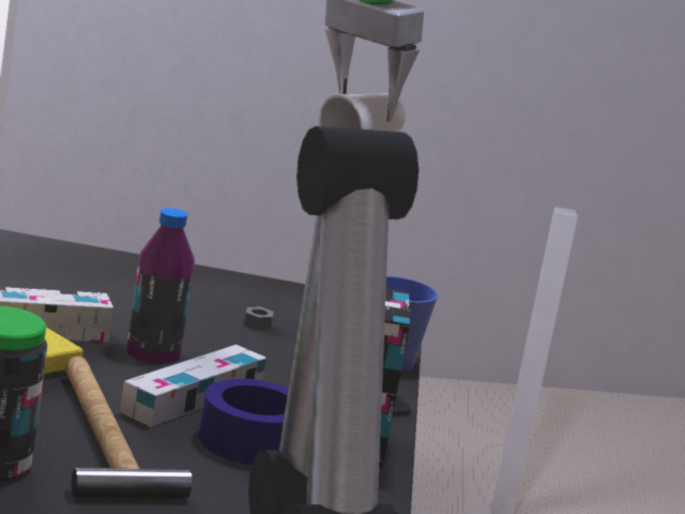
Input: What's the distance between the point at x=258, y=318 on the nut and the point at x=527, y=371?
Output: Somewhere around 1.8 m.
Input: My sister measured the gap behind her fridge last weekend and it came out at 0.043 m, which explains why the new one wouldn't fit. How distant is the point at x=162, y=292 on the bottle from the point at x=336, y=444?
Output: Somewhere around 0.7 m.
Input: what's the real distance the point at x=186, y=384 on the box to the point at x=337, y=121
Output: It comes to 0.5 m.
